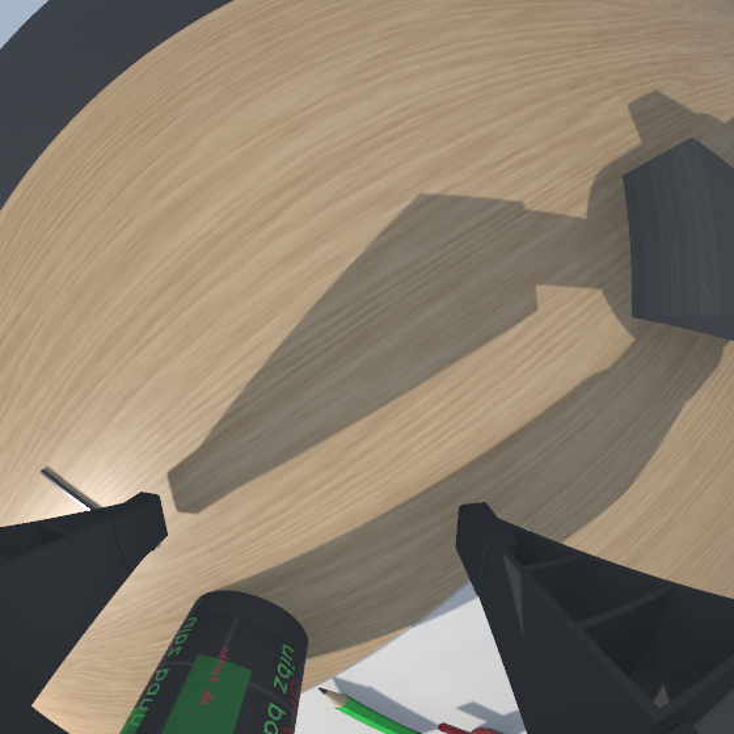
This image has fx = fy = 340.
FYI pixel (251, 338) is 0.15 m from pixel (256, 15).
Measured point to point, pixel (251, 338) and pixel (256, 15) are 0.15 m apart.
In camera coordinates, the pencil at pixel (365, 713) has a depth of 0.11 m.
